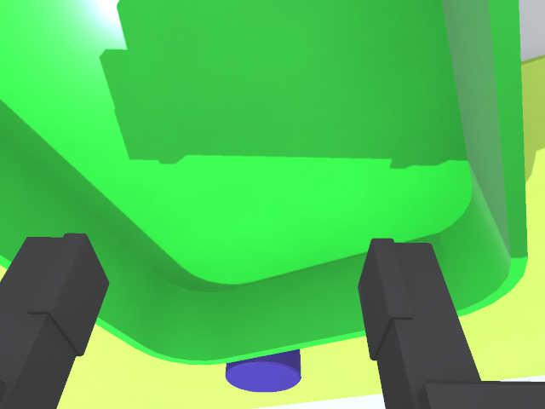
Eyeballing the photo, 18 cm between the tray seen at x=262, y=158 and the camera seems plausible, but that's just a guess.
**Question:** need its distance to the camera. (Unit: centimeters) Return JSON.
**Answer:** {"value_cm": 13}

